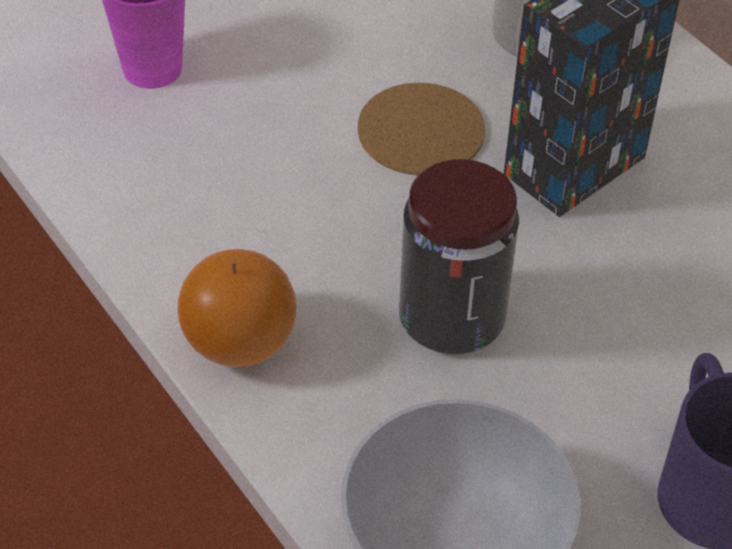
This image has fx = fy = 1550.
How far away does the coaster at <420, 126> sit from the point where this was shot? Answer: 1200 mm
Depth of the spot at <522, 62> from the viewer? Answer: 1082 mm
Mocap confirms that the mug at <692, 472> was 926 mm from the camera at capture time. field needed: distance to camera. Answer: 926 mm
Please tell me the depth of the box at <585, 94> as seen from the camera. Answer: 1057 mm
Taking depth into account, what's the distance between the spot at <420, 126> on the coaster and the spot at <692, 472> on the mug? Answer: 392 mm
